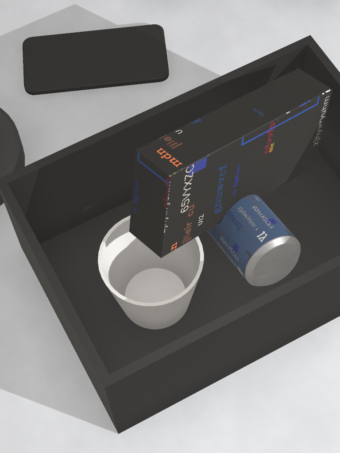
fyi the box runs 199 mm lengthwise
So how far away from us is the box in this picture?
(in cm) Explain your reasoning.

True size: about 19.9 cm (from the question)
Edge pixels: (130, 214), (331, 95)
Size in the image = sqrt((331 - 130)^2 + (214 - 95)^2) = 234 px
Focal length: about 940 px
Distance from the camera = focal length * true size / size in the image = 940 * 19.9 / 234 = 79.9 cm
